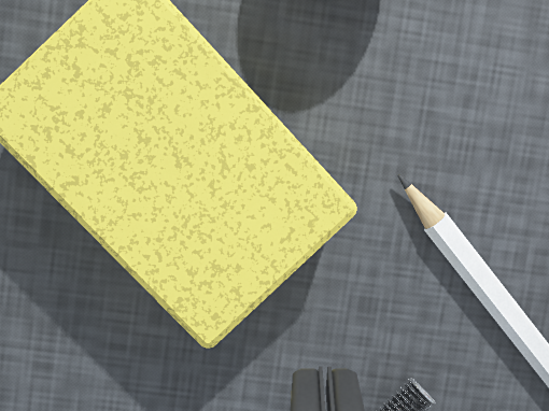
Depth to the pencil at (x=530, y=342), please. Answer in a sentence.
Along the camera's viewing axis, the pencil at (x=530, y=342) is 0.215 m out.
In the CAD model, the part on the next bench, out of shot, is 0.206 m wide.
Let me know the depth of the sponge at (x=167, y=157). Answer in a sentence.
The sponge at (x=167, y=157) has a depth from the camera of 0.178 m.
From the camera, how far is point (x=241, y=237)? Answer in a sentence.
The range from the camera to point (x=241, y=237) is 0.181 m.
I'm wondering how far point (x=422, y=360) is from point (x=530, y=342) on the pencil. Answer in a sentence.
The segment joining point (x=530, y=342) on the pencil and point (x=422, y=360) has a length of 0.036 m.
